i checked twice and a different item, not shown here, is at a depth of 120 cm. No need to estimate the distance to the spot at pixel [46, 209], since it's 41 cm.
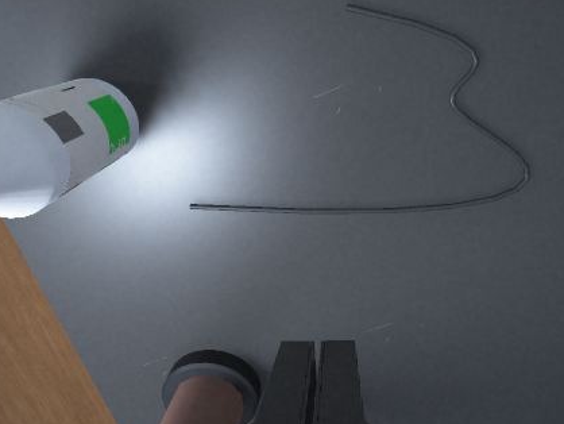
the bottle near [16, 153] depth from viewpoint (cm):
26
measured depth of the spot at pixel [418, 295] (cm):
38.9
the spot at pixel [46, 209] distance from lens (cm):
41
